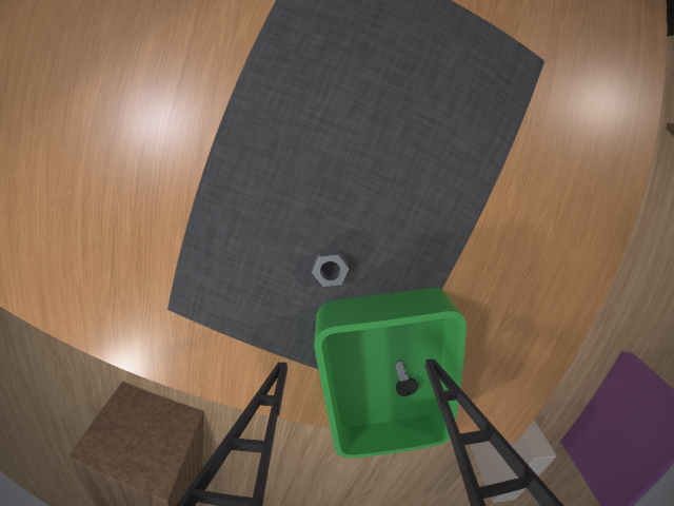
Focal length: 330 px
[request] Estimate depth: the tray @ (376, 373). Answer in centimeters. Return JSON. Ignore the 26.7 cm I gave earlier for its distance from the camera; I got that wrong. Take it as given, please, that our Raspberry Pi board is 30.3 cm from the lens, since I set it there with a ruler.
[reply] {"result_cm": 30.6}
